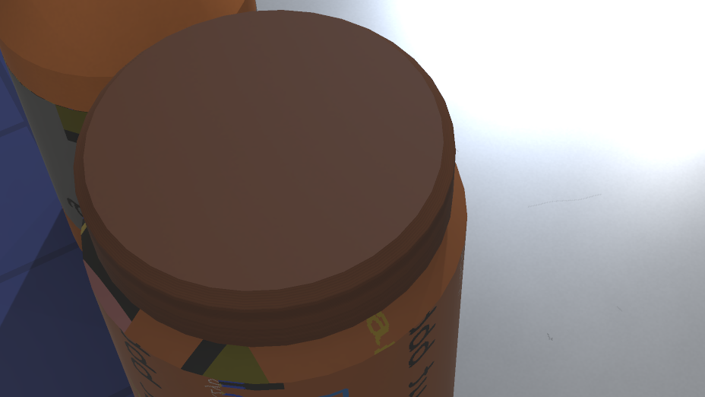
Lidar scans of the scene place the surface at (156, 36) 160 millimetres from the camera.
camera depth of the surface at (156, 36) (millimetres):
160
